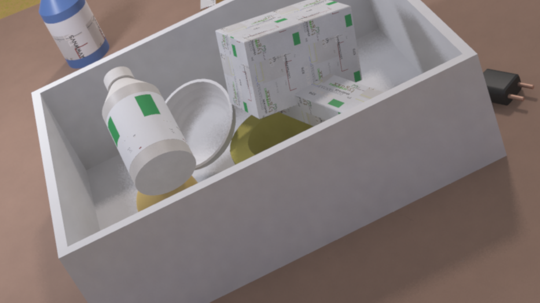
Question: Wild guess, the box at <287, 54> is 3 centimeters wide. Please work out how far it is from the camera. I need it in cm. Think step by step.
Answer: Actual span ≈ 8.6 cm
Edges: (275, 10), (302, 89)
Span in the image = √((302 − 275)² + (89 − 10)²) = 83 px
Focal length ≈ 990 px
Depth = focal length × actual span / span in the image = 990 × 8.6 / 83 = 102.6 cm
